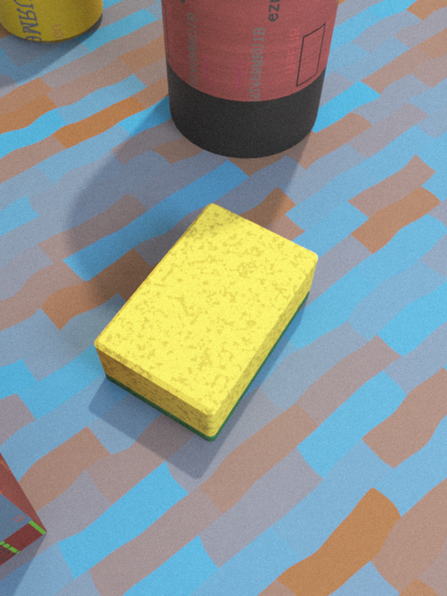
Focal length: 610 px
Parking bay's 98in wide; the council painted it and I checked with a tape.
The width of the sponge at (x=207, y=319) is 2.5in.
